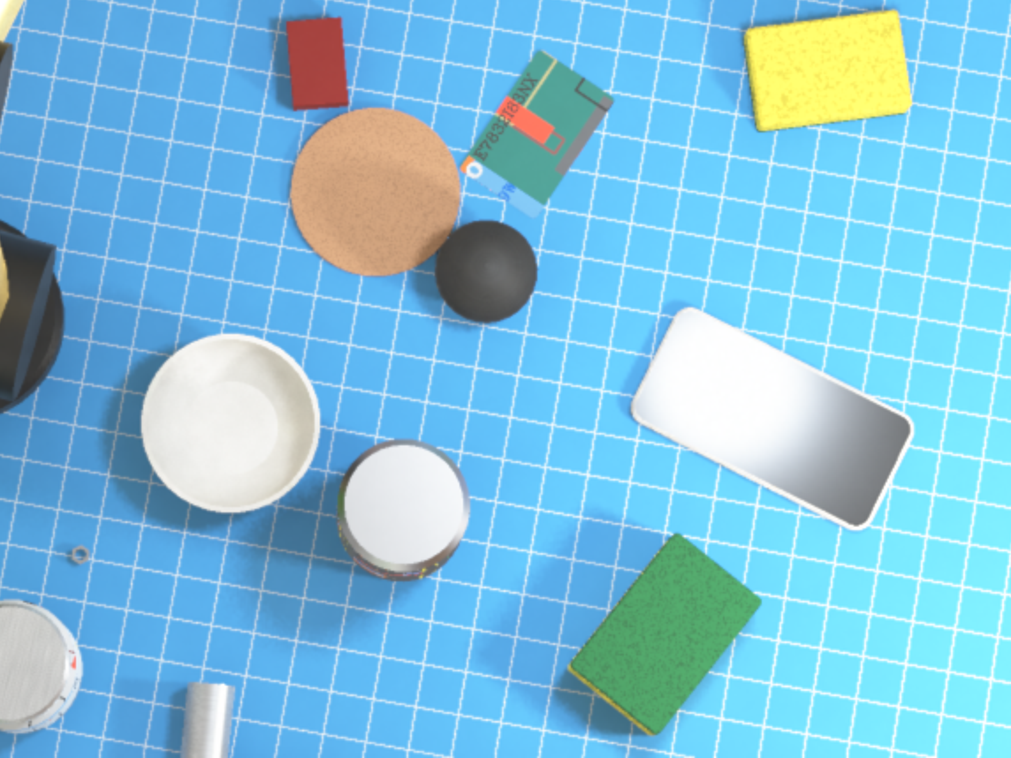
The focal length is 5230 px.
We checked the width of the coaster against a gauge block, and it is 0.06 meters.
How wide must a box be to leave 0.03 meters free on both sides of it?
0.12 meters
